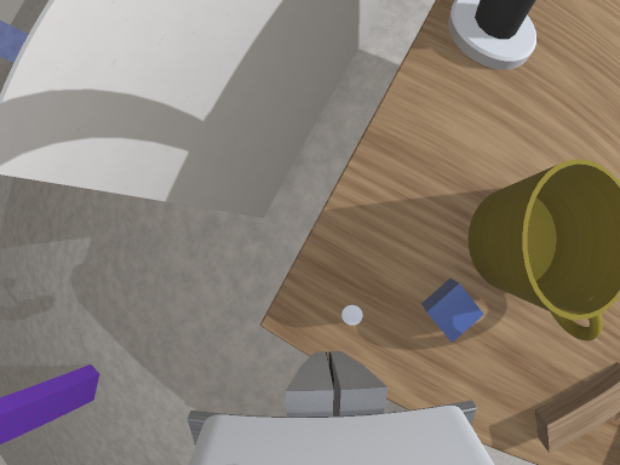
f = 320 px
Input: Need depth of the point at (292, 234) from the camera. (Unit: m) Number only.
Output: 1.1
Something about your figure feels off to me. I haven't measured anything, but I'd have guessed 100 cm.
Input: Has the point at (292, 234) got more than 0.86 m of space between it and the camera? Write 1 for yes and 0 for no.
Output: 1
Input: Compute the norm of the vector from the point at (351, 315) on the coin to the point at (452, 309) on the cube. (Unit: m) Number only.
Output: 0.086
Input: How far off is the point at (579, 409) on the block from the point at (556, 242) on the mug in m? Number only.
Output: 0.161
